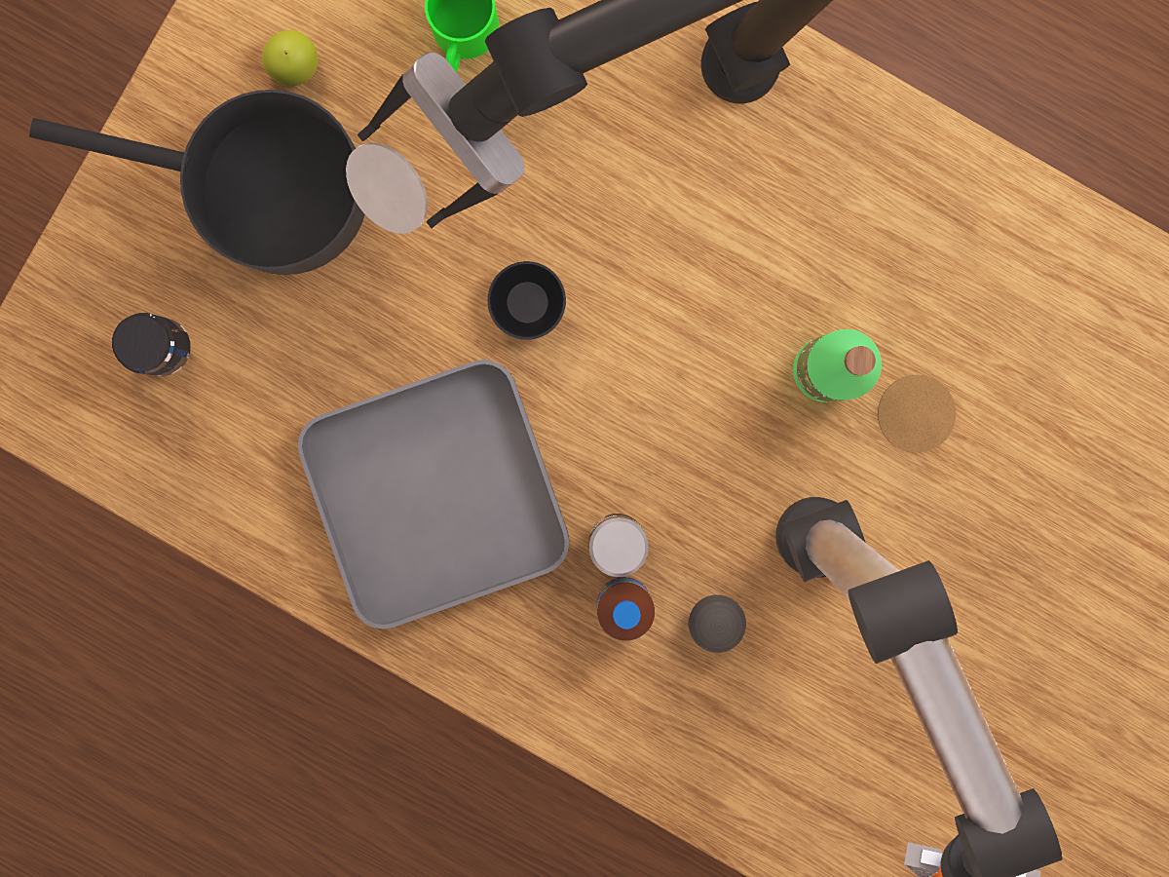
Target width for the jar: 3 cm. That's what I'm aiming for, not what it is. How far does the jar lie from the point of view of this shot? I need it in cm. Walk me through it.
Physical size ≈ 6.6 cm
Edges: (143, 373), (158, 316)
Apparent size = √((158 - 143)² + (373 - 316)²) = 59 px
Focal length ≈ 2010 px
Distance from the camera = focal length × physical size / apparent size = 2010 × 6.6 / 59 = 224.8 cm
